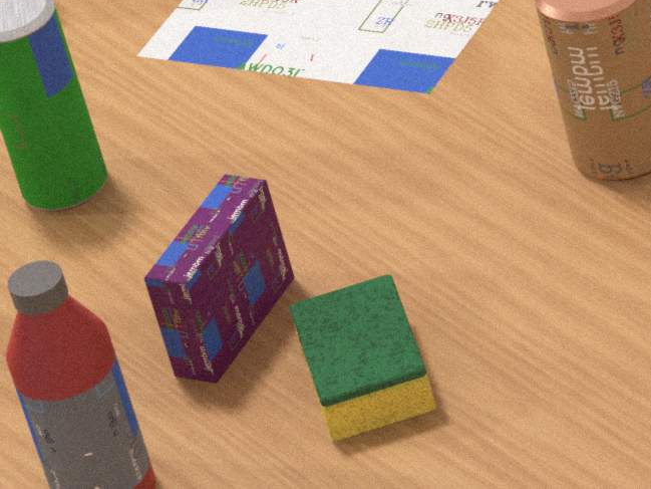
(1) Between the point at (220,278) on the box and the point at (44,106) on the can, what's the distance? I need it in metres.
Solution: Just about 0.2 metres.
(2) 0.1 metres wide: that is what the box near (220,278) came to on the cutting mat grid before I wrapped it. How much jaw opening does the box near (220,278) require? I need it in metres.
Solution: Using the given value, 0.1 metres.
